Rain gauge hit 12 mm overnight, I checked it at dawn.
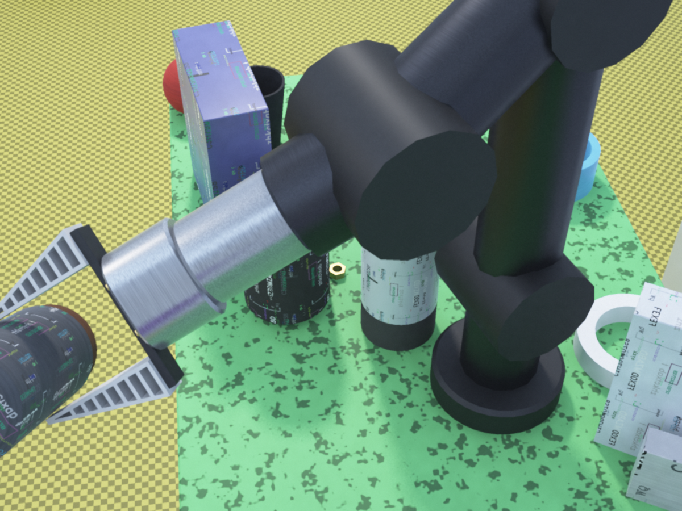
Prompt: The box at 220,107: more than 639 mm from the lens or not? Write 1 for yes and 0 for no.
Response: 1

